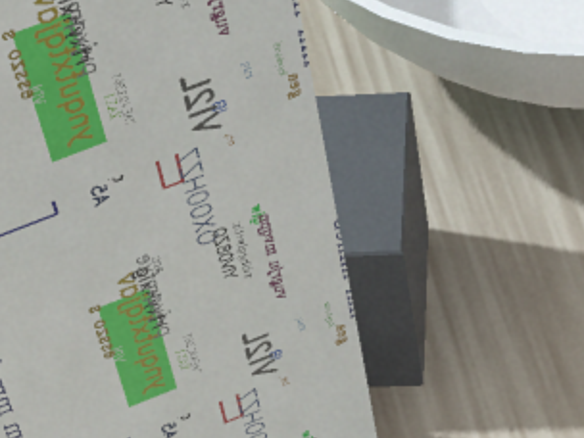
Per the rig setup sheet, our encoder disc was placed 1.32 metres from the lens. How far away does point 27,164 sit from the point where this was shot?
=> roughly 0.303 metres
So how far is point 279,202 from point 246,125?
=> roughly 0.017 metres
